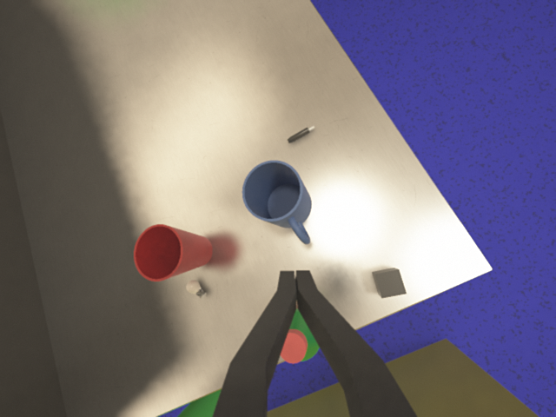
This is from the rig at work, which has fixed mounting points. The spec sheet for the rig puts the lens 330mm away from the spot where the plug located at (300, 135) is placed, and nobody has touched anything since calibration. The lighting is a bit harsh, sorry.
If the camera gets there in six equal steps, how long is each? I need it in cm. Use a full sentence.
That comes to 5.5 cm.
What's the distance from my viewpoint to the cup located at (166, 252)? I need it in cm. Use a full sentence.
The distance from the camera to the cup located at (166, 252) is 31.6 cm.
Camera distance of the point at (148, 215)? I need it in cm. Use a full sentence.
The depth of the point at (148, 215) is 37.5 cm.
